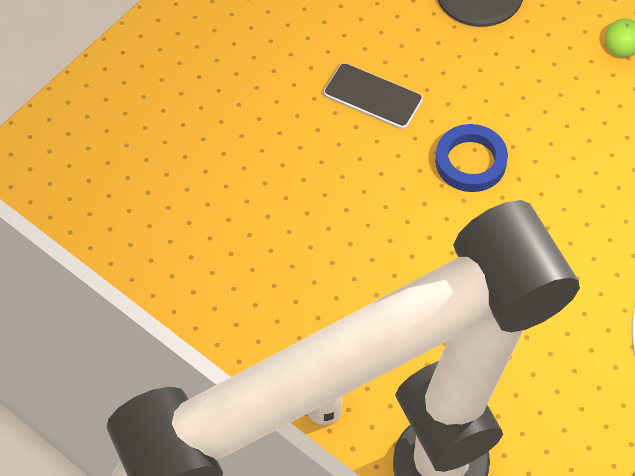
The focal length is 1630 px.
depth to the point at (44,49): 11.4 ft
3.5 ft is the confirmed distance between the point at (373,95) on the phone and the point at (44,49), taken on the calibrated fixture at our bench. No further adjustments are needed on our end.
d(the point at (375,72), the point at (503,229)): 2.9 ft
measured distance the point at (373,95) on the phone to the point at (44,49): 3.5 ft
